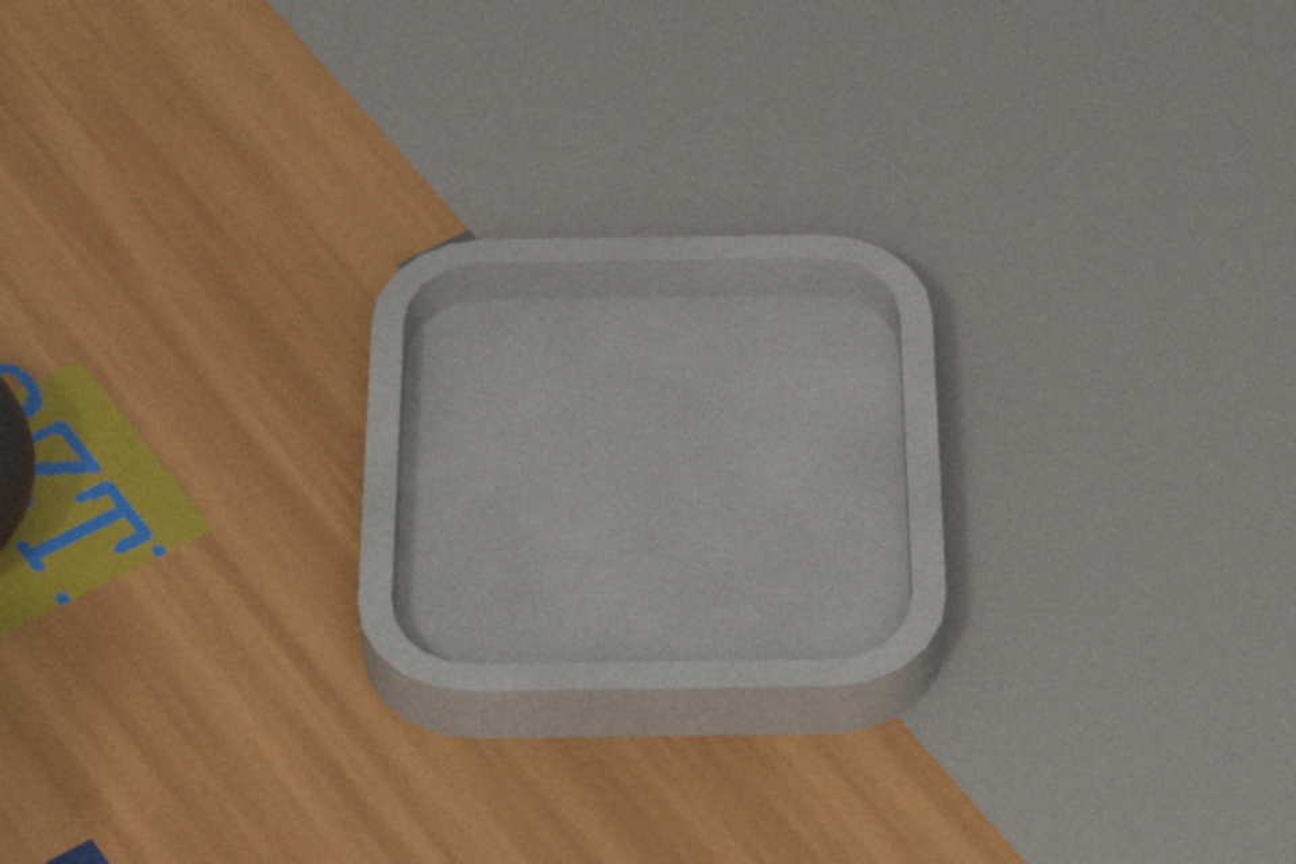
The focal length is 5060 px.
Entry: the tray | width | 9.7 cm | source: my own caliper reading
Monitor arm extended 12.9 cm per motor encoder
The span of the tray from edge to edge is 9.7 cm.
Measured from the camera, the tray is 86.3 cm away.
